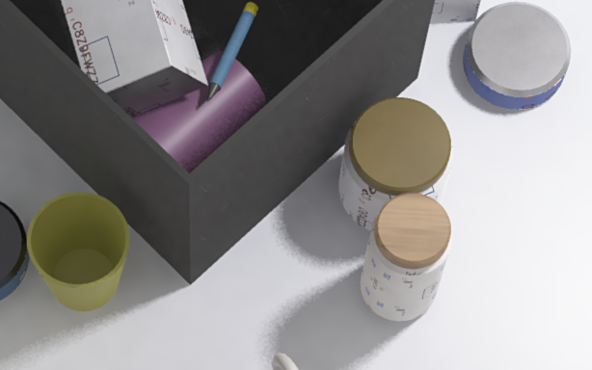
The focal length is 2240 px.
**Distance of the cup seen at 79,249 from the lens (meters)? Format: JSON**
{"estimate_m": 1.79}

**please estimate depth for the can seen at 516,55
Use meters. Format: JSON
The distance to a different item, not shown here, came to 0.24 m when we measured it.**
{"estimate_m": 1.83}

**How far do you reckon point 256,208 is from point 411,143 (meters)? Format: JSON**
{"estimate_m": 0.14}

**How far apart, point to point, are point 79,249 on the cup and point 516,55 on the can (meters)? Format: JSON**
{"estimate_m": 0.39}

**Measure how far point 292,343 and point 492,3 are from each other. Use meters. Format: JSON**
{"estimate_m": 0.34}

